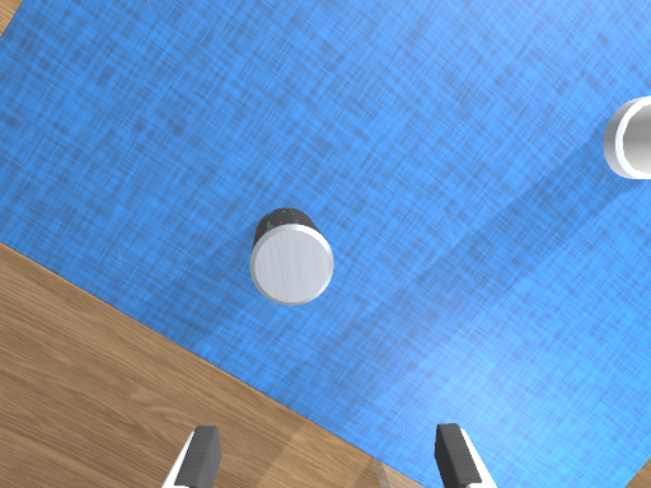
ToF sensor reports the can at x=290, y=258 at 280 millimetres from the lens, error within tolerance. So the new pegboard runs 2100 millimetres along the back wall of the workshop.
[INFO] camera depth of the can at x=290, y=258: 280 millimetres
